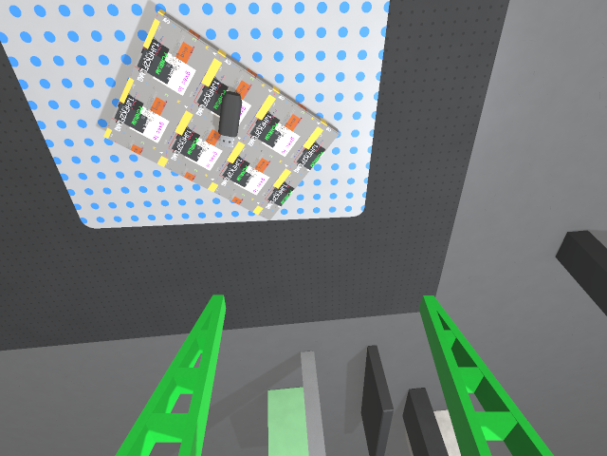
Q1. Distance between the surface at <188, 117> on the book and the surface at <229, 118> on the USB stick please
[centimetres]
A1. 3.9 cm

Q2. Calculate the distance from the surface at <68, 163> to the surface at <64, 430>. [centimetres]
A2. 214.1 cm

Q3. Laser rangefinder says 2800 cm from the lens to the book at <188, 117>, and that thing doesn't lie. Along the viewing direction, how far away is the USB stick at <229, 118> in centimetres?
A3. 33.5 cm

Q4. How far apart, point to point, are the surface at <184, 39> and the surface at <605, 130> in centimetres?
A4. 127 cm

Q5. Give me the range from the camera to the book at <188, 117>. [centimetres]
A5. It looks closer to 34.2 cm, so I'd double-check that 2800 cm.

